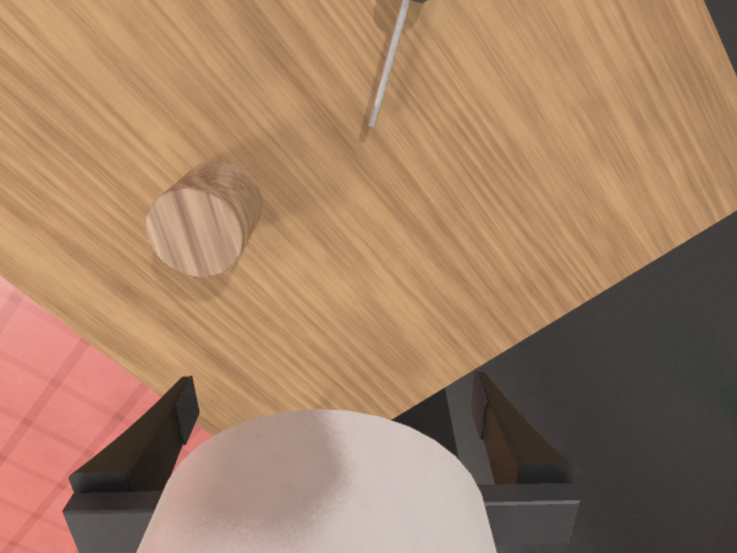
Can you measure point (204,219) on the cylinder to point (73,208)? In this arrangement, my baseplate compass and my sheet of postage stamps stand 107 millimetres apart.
105 millimetres
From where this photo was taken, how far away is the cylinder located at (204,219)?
231 millimetres
